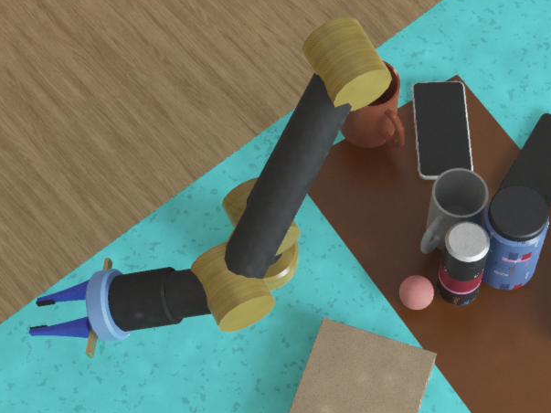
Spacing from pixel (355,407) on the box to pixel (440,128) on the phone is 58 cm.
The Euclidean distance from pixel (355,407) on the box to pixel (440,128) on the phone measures 58 cm.
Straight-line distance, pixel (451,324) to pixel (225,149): 126 cm.
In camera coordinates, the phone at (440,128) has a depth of 288 cm.
